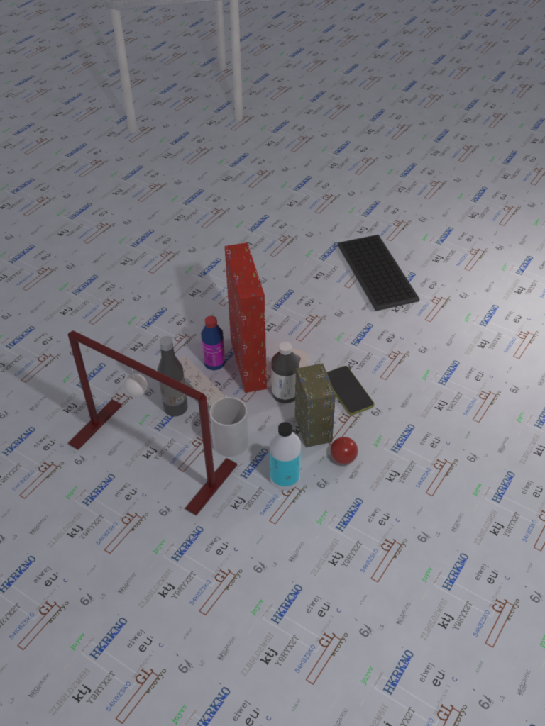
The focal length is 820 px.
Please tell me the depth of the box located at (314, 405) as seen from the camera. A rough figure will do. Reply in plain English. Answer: 1.8 m, roughly.
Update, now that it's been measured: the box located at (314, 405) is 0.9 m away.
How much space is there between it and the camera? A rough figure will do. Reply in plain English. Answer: It's 0.9 m, as stated.
